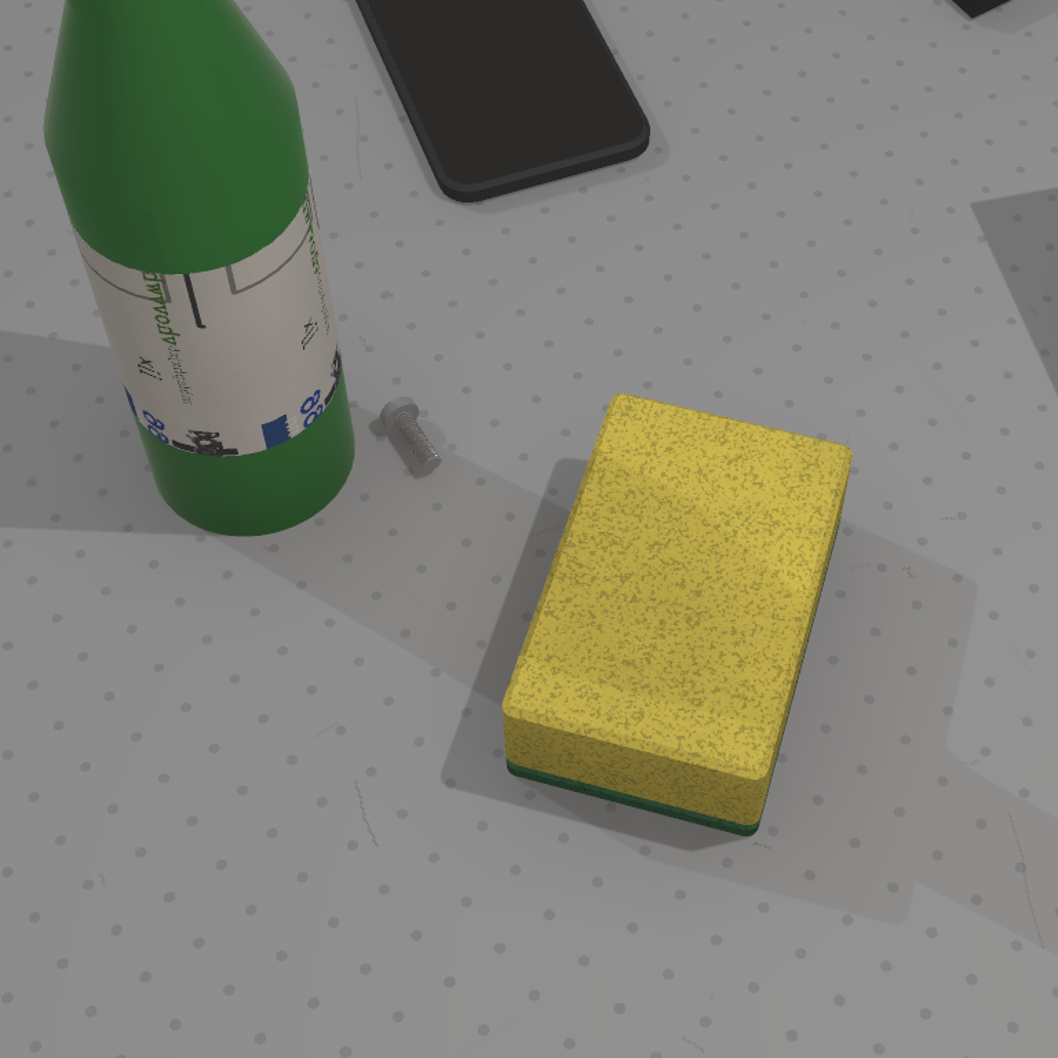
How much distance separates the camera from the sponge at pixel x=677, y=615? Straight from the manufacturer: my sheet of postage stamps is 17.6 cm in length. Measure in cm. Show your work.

Actual size ≈ 11.1 cm
Endpoints: (620, 804), (723, 416)
Apparent size = √((723 − 620)² + (804 − 416)²) = 401 px
Focal length ≈ 1980 px
Depth = focal length × actual size / apparent size = 1980 × 11.1 / 401 = 54.8 cm
